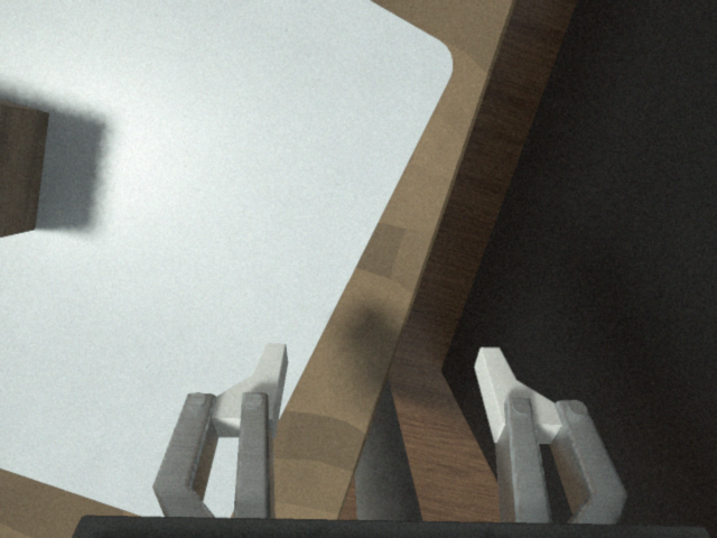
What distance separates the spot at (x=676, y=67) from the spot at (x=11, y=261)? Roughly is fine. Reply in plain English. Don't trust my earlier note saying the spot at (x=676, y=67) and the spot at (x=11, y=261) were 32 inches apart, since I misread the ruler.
Roughly 28 inches.

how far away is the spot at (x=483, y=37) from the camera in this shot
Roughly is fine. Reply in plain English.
It's about 6 inches away.

